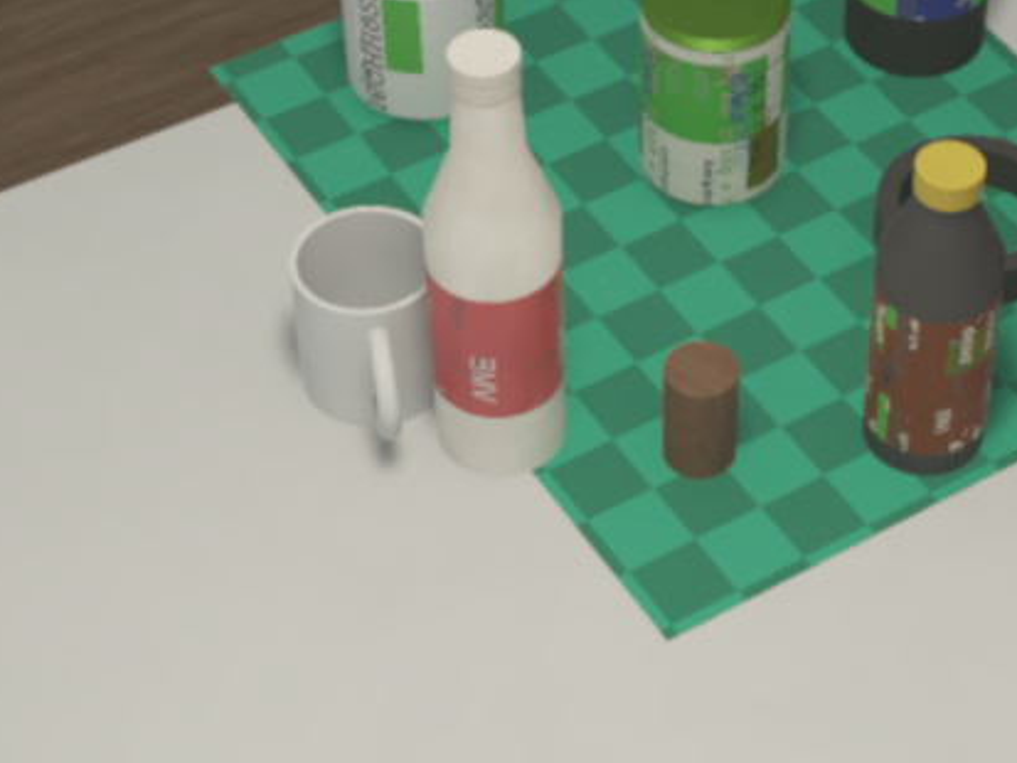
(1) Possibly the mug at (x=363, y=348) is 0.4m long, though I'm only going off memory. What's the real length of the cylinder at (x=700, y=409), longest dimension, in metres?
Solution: 0.07m
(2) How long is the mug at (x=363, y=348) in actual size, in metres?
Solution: 0.1m
